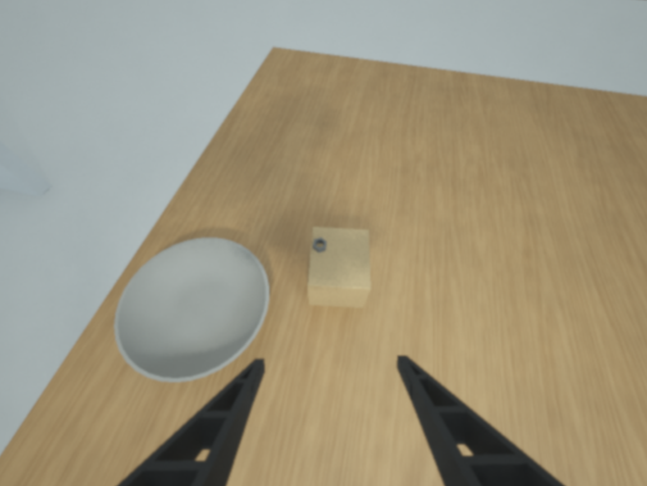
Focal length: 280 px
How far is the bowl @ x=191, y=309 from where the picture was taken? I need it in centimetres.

29.7 cm

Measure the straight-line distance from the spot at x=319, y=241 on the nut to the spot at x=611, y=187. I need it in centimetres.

44.5 cm

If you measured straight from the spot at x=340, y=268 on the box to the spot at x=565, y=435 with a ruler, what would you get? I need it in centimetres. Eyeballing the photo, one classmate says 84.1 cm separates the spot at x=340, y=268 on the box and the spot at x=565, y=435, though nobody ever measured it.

24.6 cm

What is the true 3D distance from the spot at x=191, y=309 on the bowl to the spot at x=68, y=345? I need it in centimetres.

124 cm

